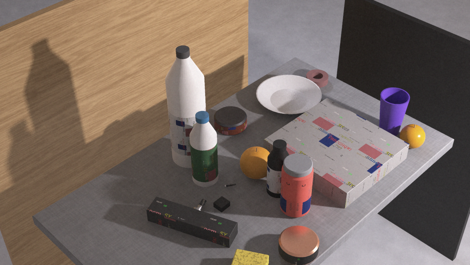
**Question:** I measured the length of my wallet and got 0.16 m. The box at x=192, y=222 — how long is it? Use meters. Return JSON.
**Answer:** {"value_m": 0.2}

